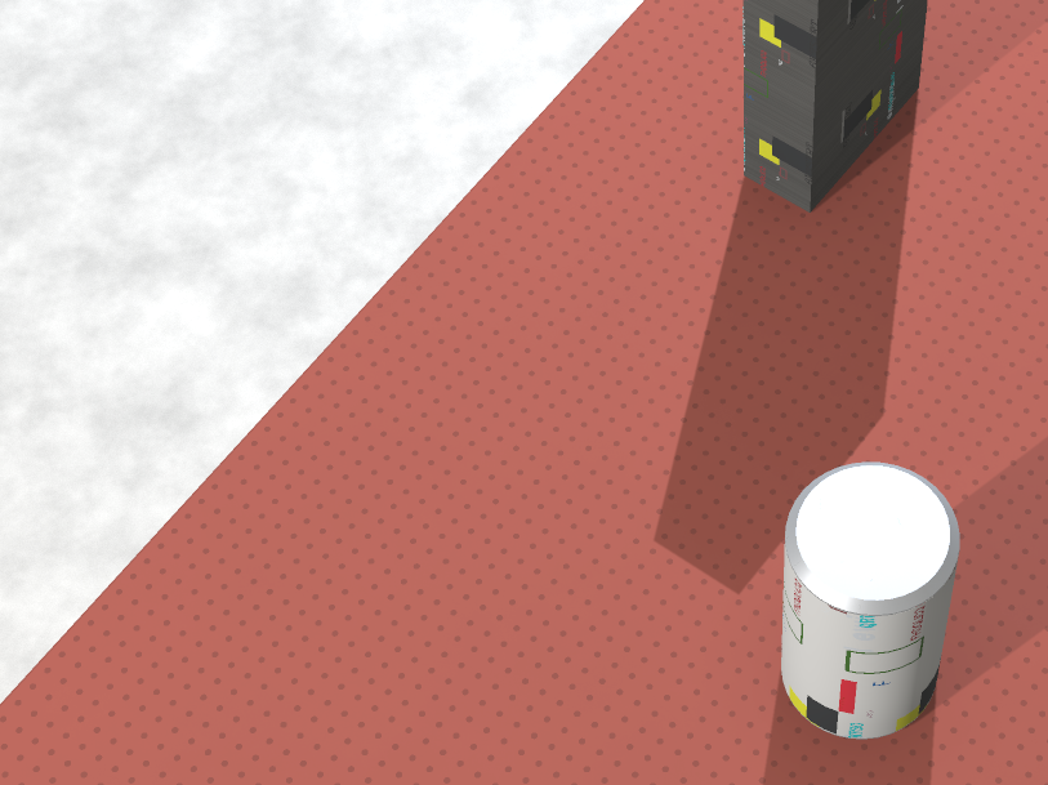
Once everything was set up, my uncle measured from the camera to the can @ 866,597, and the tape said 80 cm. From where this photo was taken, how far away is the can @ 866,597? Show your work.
Depth = 80.0 cm (given)
No estimate is needed, so the answer is 80.0 cm.
